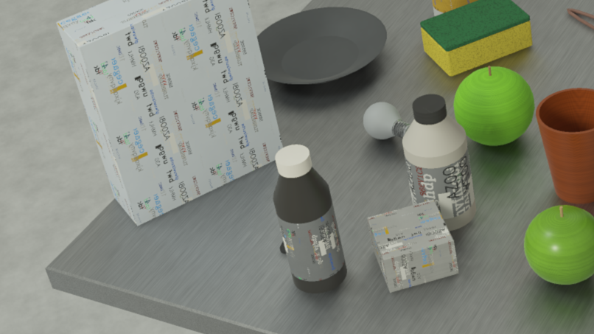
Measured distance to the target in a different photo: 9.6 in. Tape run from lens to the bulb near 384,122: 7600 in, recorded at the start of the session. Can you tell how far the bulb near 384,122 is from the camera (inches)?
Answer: About 55.6 in, going by the photo. Is 7600 in a typo?
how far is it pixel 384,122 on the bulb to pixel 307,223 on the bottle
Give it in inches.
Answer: 9 in
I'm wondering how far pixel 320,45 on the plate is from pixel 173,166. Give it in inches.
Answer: 11.6 in
